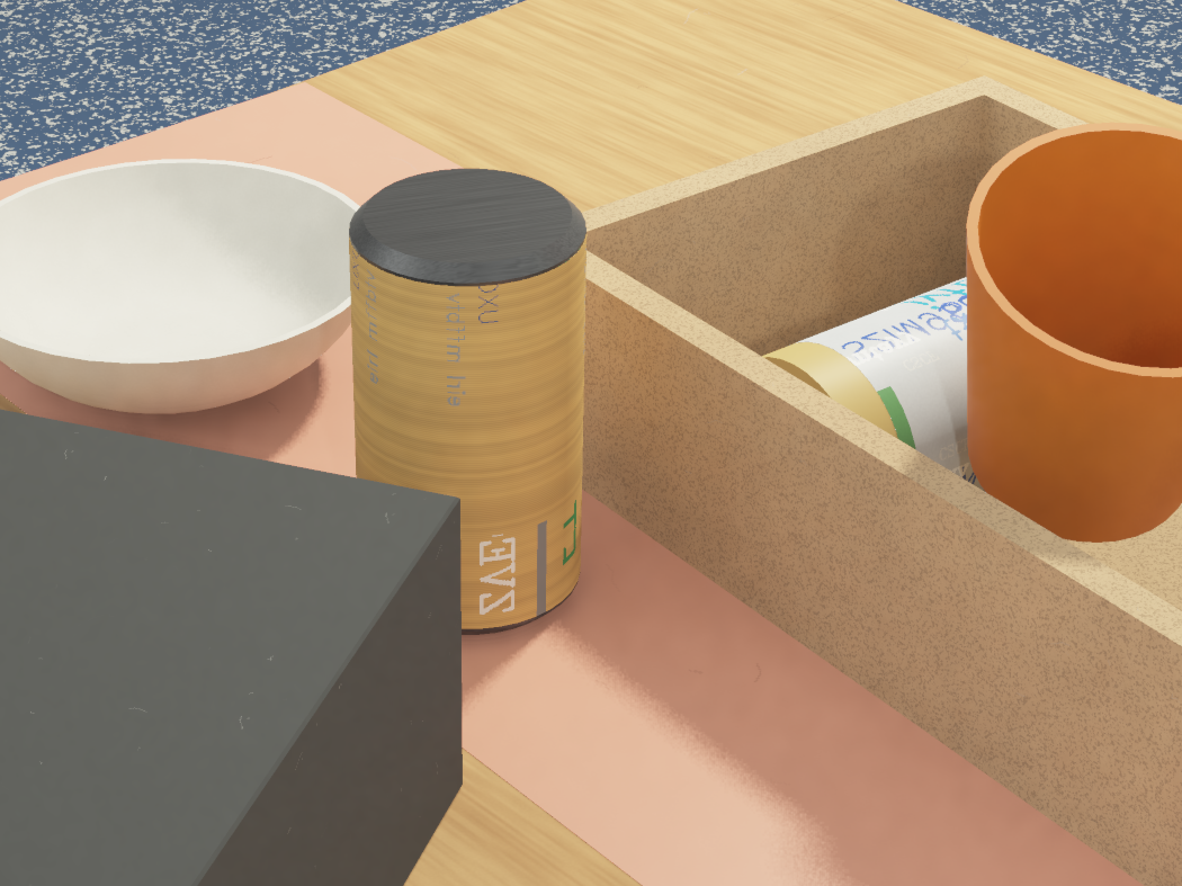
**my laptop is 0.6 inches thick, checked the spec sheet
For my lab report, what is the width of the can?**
2.5 inches

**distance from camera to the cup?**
31.9 inches

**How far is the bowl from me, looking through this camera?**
39.1 inches

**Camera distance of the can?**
30.3 inches

